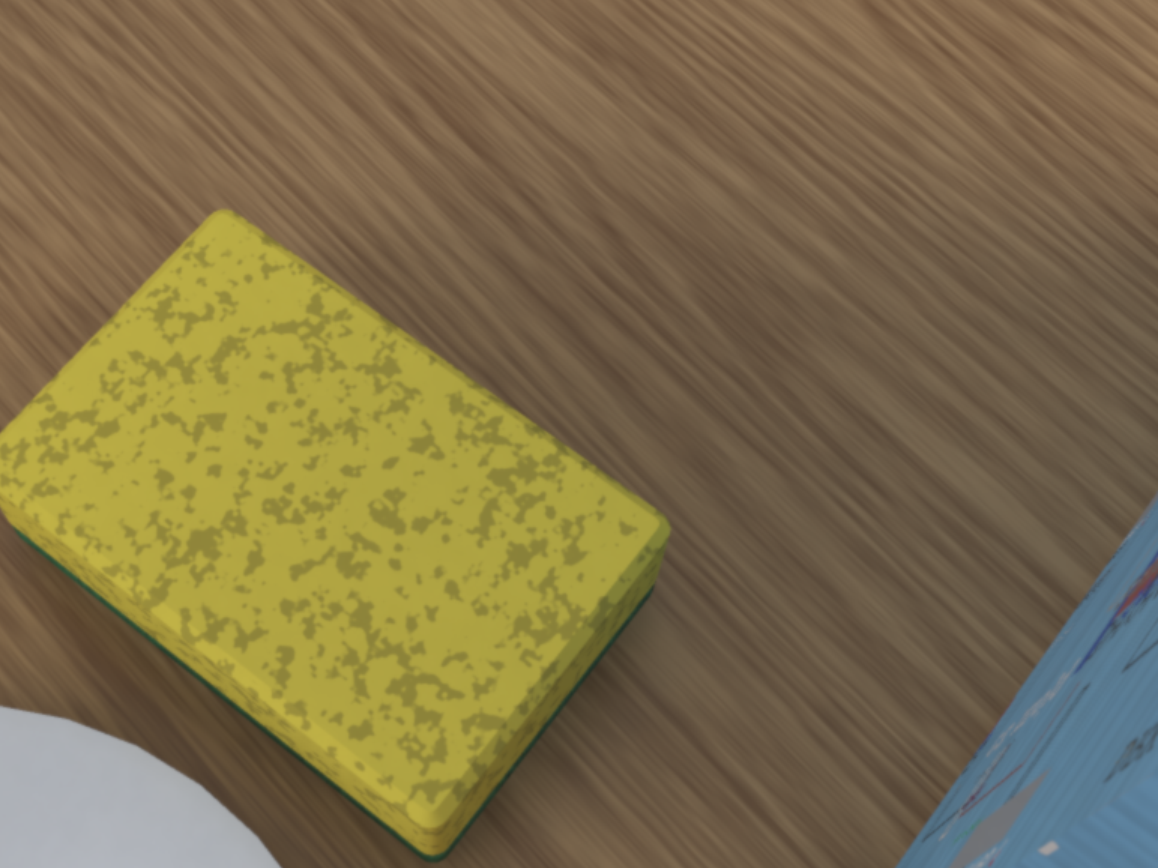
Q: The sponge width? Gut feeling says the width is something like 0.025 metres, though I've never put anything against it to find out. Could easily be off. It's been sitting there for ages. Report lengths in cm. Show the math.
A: Depth ~ 30.3 cm
Opposite edges: (196, 677), (443, 360)
Span in the image = sqrt((443 - 196)**2 + (677 - 360)**2) = 402 px
Focal length ~ 1820 px
True span = depth * span in the image / focal length = 30.3 * 402 / 1820 = 6.7 cm
